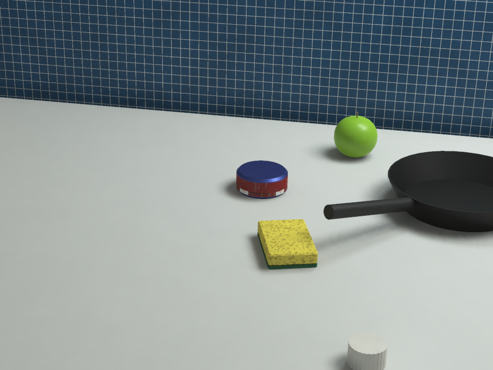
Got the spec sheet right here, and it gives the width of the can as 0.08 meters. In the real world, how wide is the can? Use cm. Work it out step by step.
Actual span = 8.0 cm (from the question)
There's nothing to calculate: the width is 8.0 cm.
